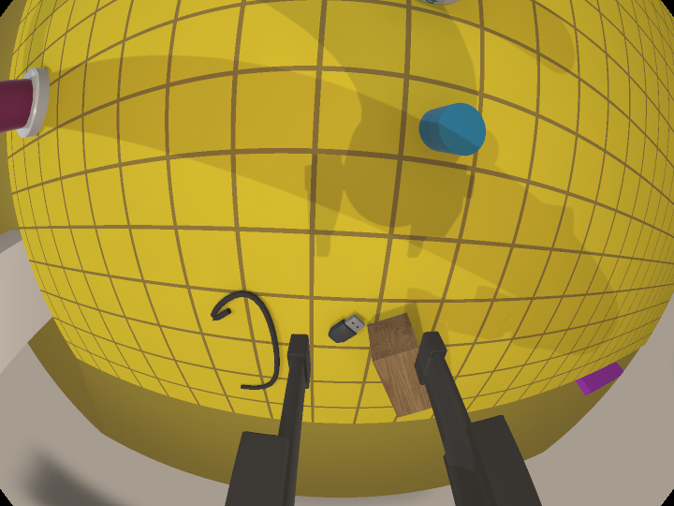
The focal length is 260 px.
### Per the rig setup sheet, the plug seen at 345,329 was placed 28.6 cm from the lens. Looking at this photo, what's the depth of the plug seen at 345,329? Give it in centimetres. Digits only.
28.6

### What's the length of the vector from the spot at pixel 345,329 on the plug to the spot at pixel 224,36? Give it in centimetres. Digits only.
33.9

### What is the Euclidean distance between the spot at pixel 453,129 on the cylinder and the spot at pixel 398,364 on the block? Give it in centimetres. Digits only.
22.7

